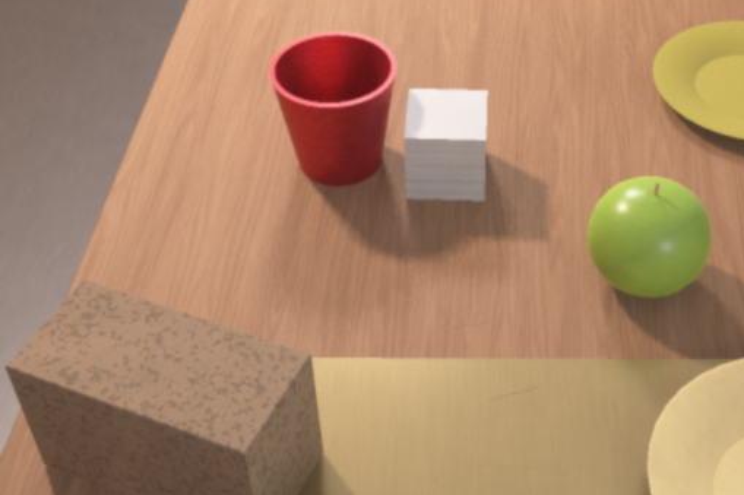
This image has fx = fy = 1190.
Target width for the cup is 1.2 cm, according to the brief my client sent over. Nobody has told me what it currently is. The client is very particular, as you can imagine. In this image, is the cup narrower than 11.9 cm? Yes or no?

yes

